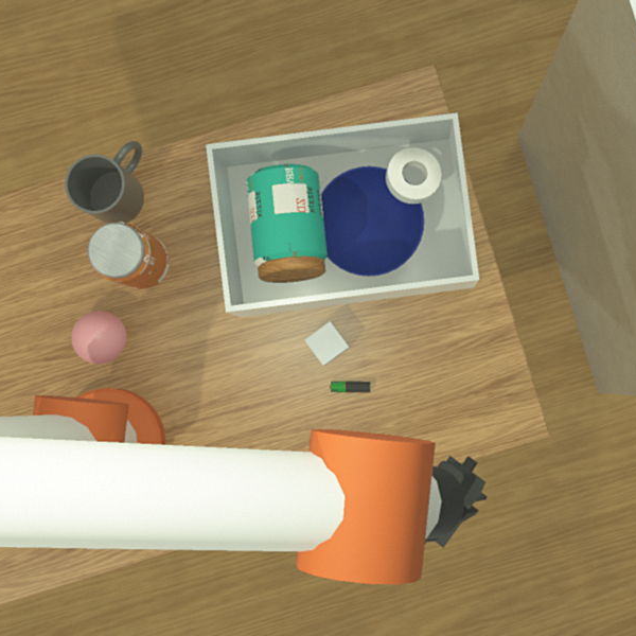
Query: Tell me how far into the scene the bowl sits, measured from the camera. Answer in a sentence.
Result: The range from the camera to the bowl is 1.49 metres.
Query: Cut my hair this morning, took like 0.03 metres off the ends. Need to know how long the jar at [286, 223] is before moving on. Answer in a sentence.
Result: The overall length of the jar at [286, 223] works out to 0.14 metres.
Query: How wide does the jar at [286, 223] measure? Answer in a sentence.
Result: Edge to edge, the jar at [286, 223] spans 0.09 metres.
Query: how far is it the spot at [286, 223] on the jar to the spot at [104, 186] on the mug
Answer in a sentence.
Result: The direct distance between the spot at [286, 223] on the jar and the spot at [104, 186] on the mug works out to 0.28 metres.
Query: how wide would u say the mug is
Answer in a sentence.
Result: The mug measures 0.09 metres across.
